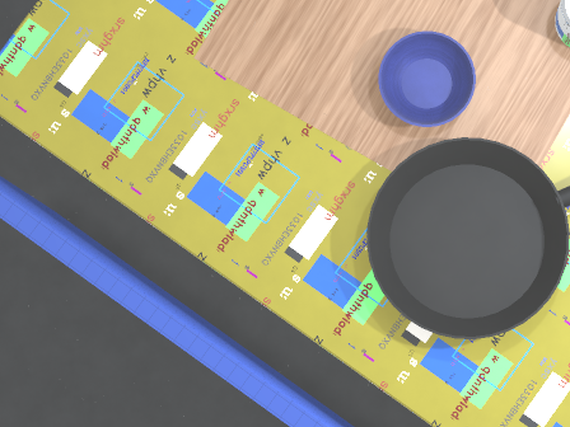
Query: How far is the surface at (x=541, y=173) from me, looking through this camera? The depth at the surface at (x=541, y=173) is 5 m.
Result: 5 m
